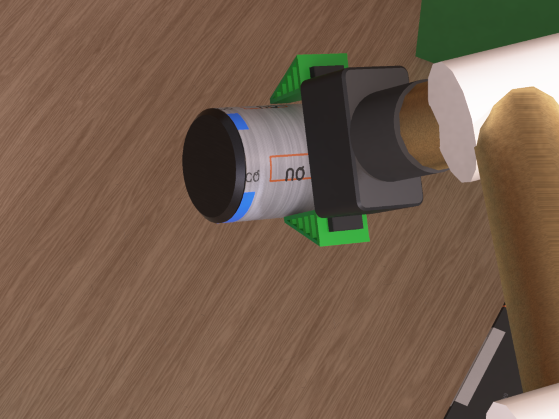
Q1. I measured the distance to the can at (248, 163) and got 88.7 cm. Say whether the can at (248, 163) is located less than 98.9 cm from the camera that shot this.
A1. Yes.

